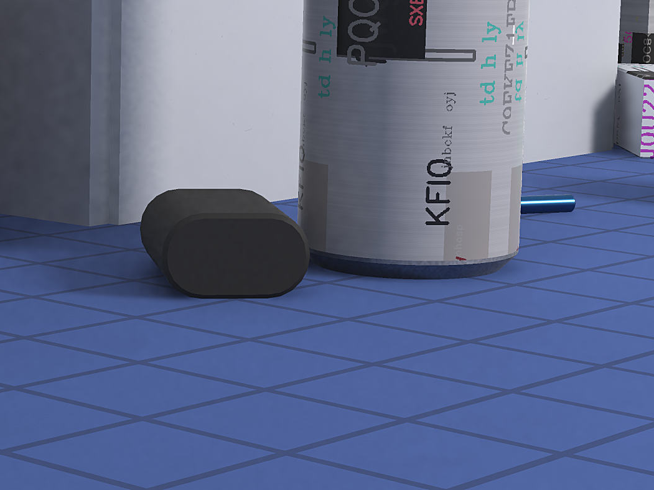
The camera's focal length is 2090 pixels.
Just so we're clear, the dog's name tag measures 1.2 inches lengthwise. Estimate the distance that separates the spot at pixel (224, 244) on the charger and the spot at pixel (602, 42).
roughly 13.4 inches
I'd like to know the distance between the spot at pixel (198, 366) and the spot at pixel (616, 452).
roughly 3.4 inches
